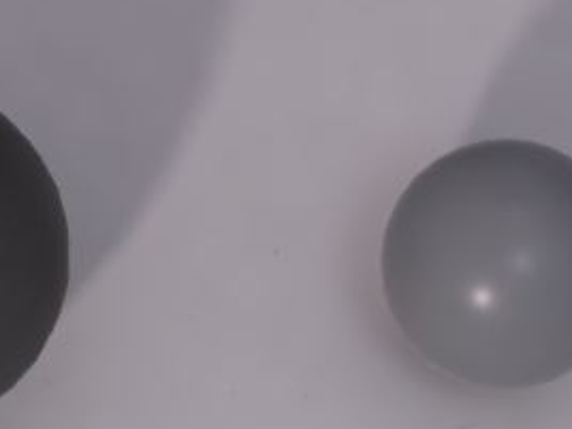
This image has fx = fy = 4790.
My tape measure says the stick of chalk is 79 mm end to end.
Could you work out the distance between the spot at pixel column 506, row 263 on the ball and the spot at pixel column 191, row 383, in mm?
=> Approximately 63 mm.
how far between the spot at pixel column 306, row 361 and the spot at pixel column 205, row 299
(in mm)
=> Approximately 20 mm.
